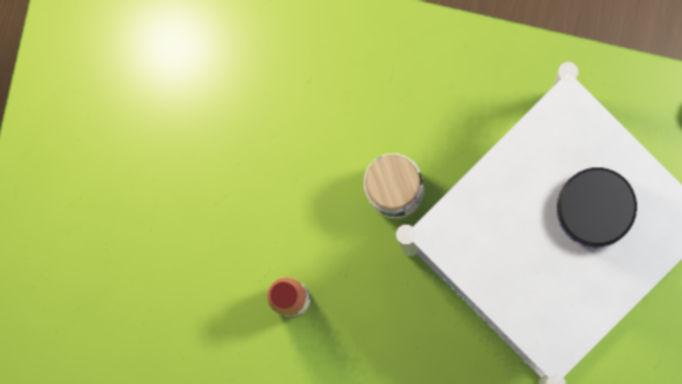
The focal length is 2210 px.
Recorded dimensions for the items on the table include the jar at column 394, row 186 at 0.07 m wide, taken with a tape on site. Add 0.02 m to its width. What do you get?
0.09 m

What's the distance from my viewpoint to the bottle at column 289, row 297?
about 2.66 m

